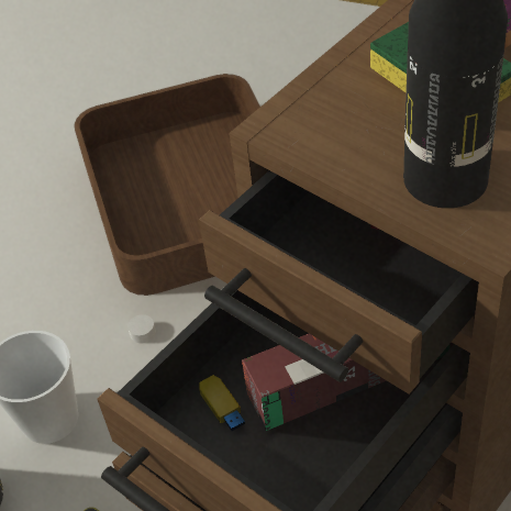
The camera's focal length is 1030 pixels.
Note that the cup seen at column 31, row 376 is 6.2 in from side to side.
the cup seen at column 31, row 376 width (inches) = 6.2
